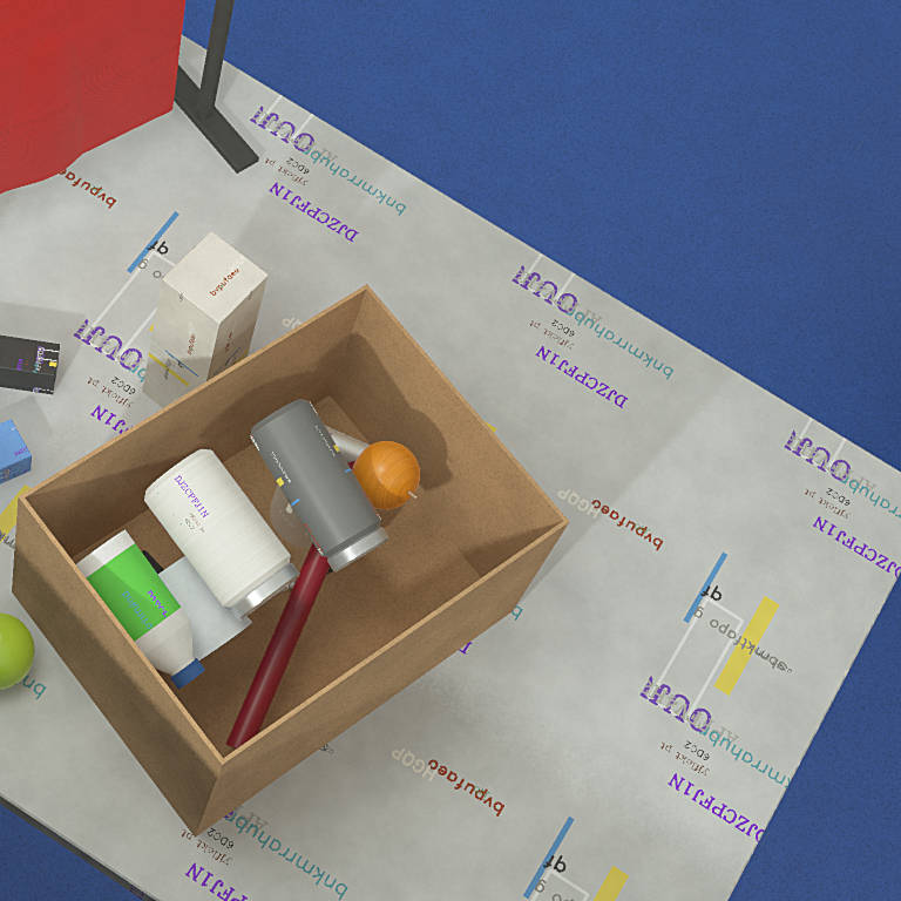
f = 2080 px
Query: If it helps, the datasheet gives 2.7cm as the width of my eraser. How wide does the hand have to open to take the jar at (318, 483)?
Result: 6cm
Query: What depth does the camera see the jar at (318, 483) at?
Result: 189cm
